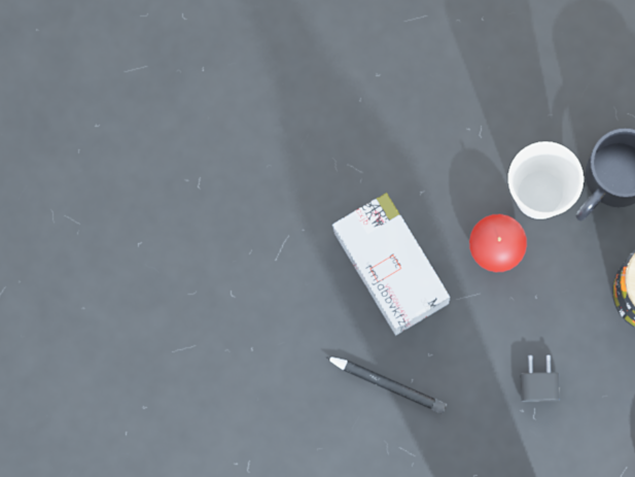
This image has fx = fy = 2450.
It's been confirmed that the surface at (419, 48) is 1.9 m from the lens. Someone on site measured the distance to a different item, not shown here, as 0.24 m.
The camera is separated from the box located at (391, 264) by 1.8 m.
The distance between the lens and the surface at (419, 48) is 1.9 m.
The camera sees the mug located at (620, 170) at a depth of 1.9 m.
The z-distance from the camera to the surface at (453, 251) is 1.9 m.
